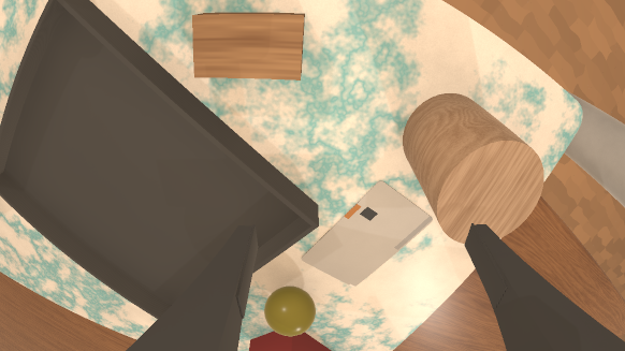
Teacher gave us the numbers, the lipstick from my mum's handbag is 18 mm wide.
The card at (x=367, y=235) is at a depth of 230 mm.
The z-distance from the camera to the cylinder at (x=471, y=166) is 128 mm.
